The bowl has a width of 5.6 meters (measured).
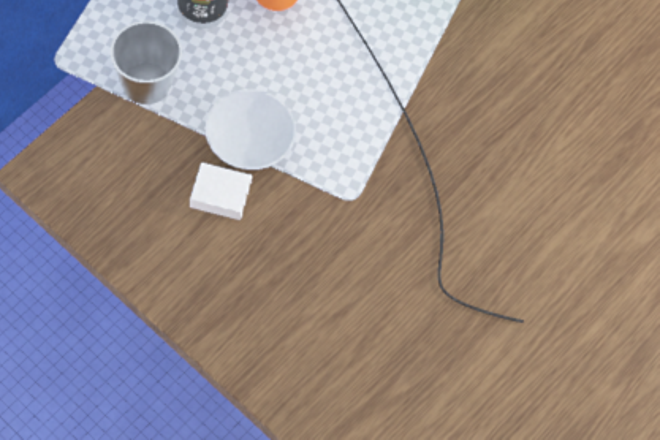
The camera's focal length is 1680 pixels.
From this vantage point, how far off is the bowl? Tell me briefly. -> 2.12 meters.
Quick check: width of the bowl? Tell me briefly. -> Roughly 0.11 meters. The 5.6 meters figure must have the wrong number or unit.
